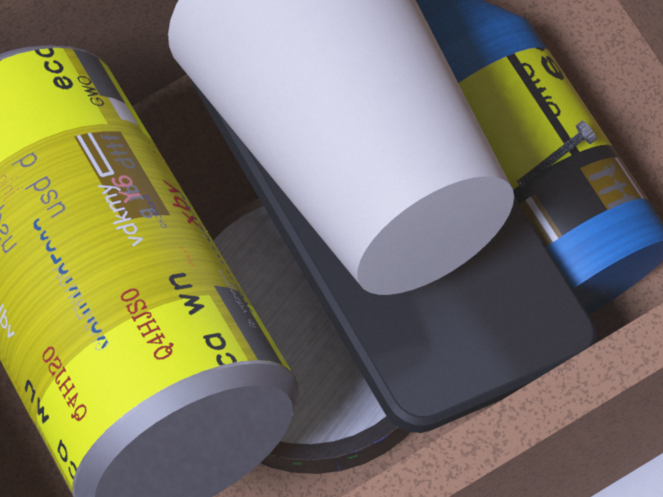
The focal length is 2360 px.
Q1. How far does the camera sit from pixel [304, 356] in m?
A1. 0.714 m

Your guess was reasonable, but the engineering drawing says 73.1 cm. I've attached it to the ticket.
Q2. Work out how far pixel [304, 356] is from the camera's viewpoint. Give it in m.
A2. 0.731 m

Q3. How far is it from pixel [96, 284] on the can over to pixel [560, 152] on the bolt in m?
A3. 0.168 m

